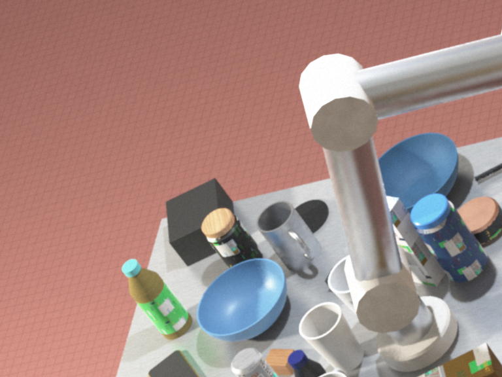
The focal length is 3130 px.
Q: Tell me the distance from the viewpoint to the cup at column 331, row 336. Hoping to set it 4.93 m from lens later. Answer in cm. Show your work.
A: Real size ≈ 6.6 cm
Edges: (319, 352), (348, 323)
Size in the image = sqrt((348 - 319)^2 + (352 - 323)^2) = 41 px
Depth = focal length * real size / size in the image = 3130 * 6.6 / 41 = 503.9 cm
